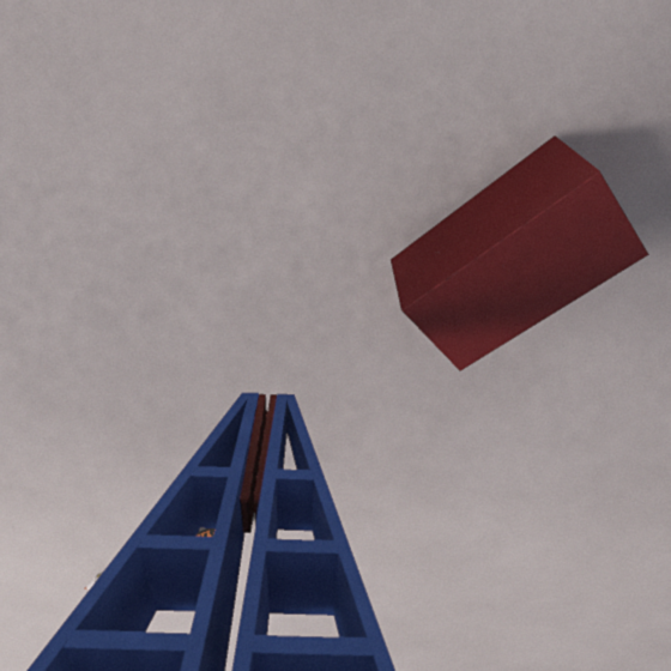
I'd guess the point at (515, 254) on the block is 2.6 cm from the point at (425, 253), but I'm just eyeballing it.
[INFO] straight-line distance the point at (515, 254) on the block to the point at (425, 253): 2.7 cm
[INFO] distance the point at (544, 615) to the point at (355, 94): 28.3 cm
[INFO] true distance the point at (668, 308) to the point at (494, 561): 14.8 cm
